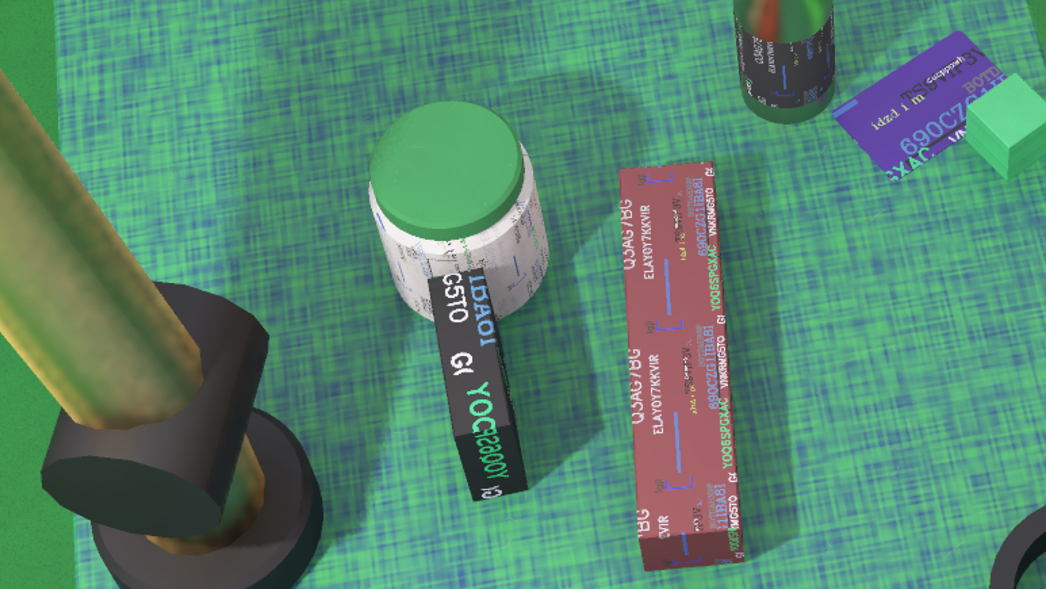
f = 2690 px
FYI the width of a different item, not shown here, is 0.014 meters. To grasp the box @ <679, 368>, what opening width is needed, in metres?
0.05 meters
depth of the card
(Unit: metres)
1.39 meters
